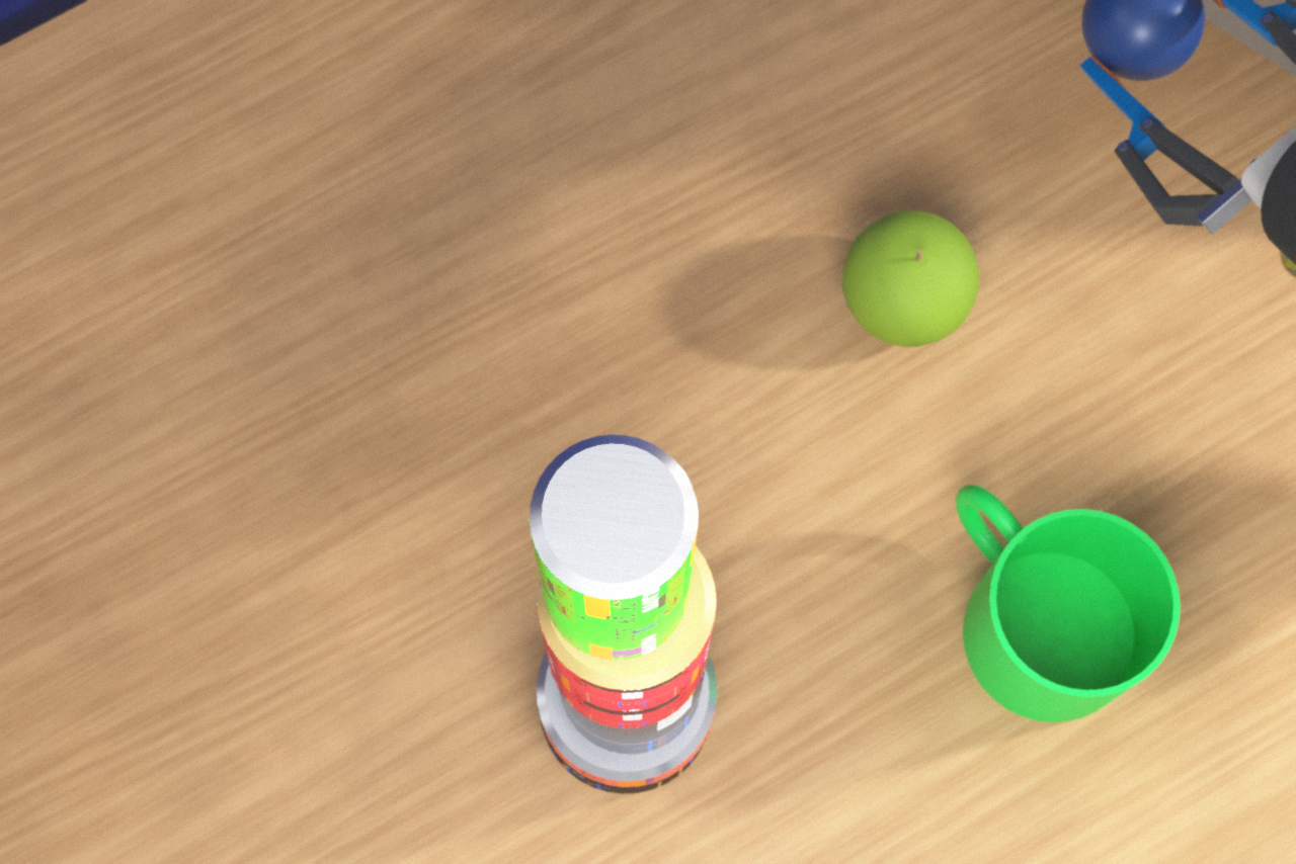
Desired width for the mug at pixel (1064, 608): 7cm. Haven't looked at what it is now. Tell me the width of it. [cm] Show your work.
Distance from the camera ≈ 112.3 cm
Endpoints: (967, 606), (1177, 594)
Size in the image = sqrt((1177 - 967)^2 + (606 - 594)^2) = 210 px
Focal length ≈ 2360 px
Physical size = distance from the camera * size in the image / focal length = 112.3 * 210 / 2360 = 10.0 cm
